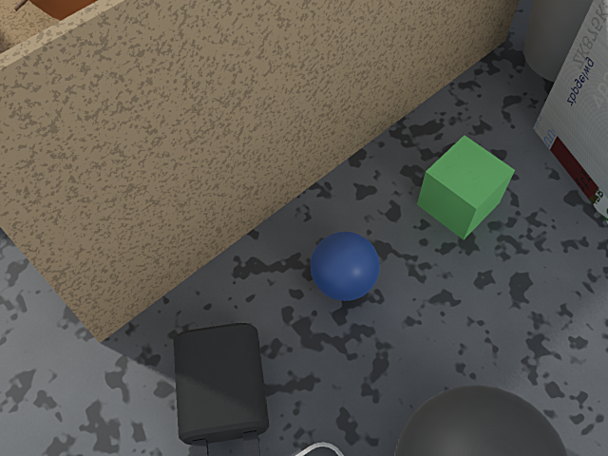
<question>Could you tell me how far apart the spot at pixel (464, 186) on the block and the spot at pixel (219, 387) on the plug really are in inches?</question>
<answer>5.9 inches</answer>
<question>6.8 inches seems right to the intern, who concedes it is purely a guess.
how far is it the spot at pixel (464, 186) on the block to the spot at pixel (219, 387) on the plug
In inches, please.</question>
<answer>5.9 inches</answer>
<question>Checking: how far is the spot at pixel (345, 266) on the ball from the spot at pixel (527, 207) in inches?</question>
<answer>4.6 inches</answer>
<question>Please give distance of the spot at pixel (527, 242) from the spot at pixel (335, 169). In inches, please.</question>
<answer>4.3 inches</answer>
